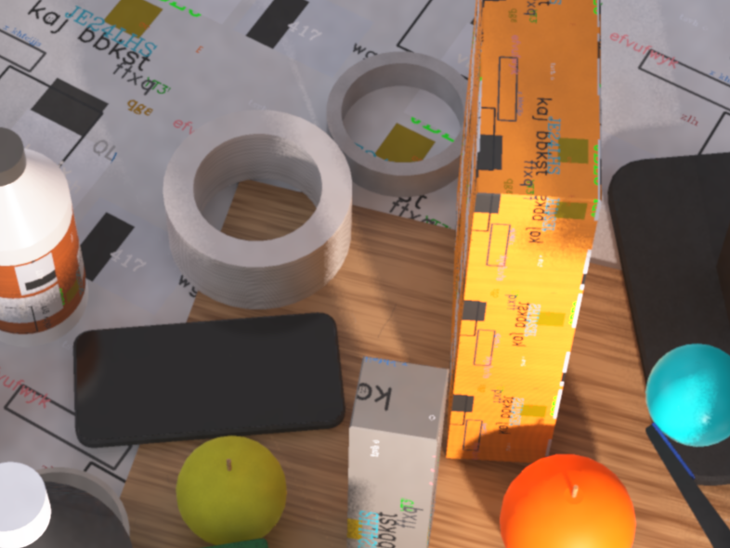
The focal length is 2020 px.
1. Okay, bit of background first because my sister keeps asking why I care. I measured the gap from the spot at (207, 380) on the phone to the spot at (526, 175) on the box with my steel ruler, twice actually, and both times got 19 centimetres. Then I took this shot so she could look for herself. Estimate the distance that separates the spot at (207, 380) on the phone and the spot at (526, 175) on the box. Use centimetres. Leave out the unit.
19
